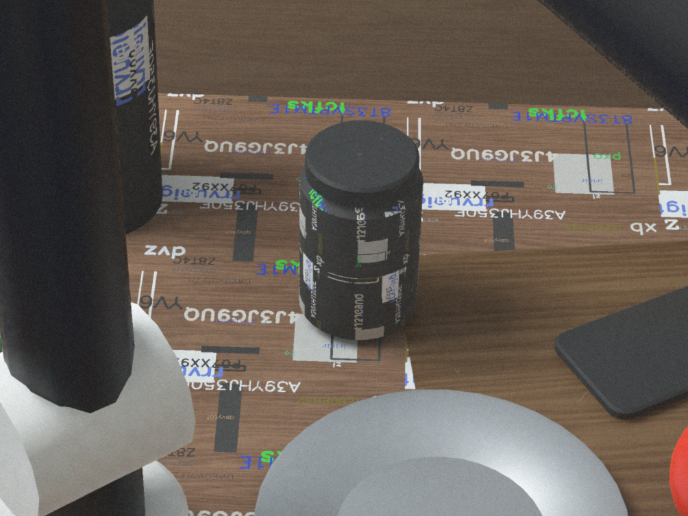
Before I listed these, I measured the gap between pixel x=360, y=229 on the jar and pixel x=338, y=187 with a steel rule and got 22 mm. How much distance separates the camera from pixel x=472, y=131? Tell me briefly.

Depth: 1090 mm.

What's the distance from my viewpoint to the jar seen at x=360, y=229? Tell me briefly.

926 mm.

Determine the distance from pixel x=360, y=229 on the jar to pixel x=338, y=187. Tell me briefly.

22 mm

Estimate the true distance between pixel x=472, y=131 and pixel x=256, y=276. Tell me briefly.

Straight line: 152 mm.

